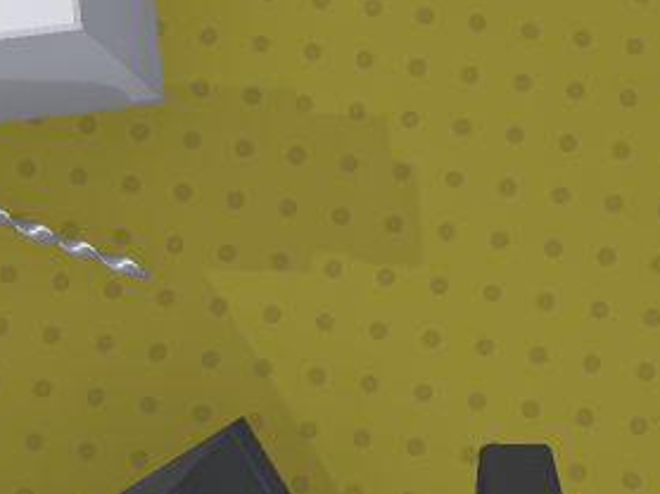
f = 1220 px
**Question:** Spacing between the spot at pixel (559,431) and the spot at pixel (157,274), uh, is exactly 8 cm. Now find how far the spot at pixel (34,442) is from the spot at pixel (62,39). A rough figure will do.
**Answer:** 9 cm

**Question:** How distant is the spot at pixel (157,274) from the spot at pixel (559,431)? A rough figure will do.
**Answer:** 8 cm

